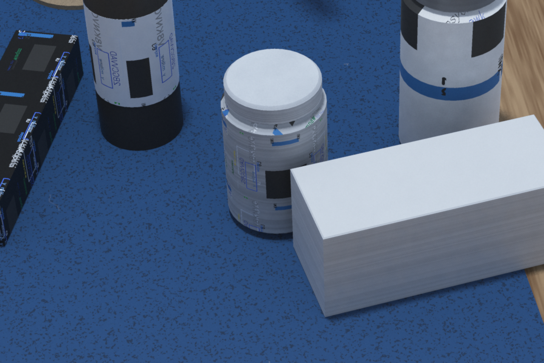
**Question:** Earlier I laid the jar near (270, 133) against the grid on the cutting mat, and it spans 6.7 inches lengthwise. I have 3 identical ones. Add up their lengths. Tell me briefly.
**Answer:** Going by the figure you gave, it's 20.1 inches.

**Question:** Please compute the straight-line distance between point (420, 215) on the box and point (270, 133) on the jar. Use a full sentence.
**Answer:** A string stretched from point (420, 215) on the box to point (270, 133) on the jar would measure 5.9 inches.

